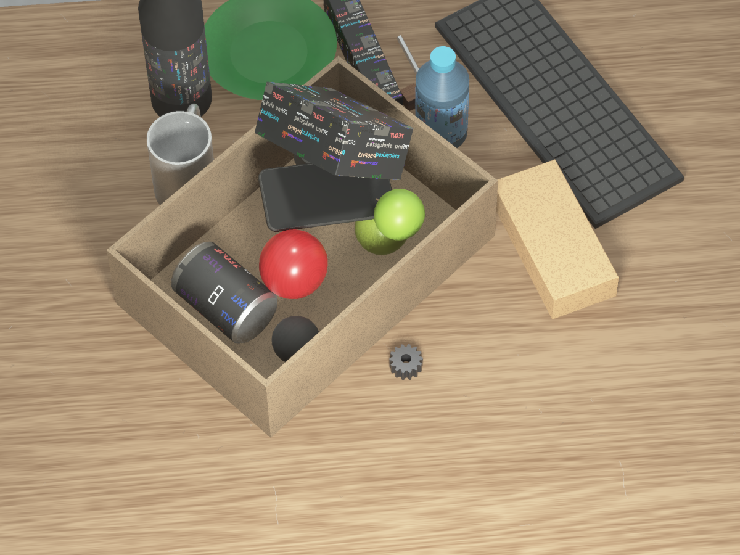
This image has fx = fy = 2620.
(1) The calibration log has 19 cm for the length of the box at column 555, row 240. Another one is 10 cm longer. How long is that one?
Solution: It works out to 29 cm.
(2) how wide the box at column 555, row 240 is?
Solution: 9 cm
